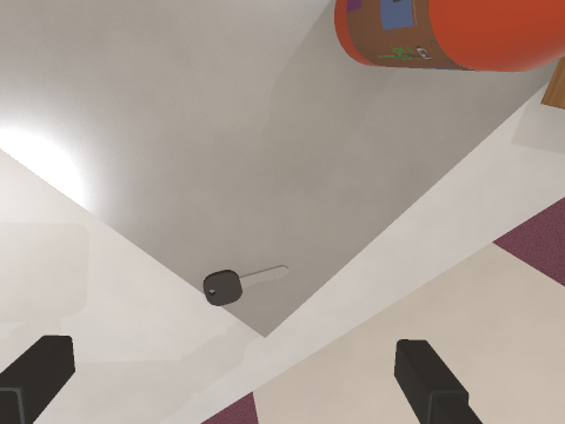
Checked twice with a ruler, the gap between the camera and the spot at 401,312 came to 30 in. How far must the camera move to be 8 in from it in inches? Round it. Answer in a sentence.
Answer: That would be 22 in.
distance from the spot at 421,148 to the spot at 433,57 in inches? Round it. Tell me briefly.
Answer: 4 in
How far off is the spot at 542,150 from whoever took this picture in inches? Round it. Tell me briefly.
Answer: Depth: 10 in.
